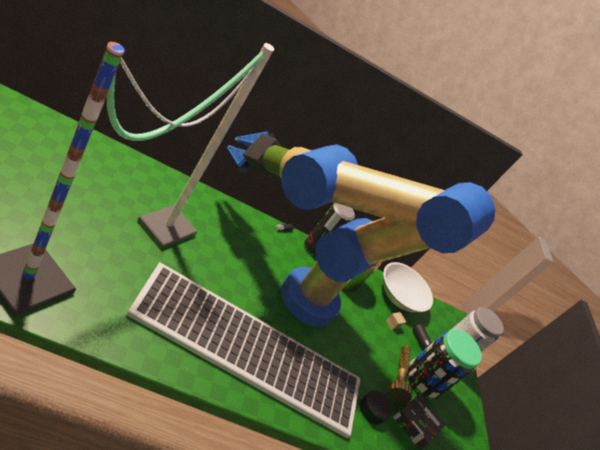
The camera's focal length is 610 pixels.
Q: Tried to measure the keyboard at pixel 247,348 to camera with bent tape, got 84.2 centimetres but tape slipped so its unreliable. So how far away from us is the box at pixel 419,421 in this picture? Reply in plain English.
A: 113.2 centimetres, roughly.
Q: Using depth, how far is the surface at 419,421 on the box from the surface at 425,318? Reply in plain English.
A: ~31.7 centimetres
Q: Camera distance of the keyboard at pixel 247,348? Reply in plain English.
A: 105.7 centimetres.
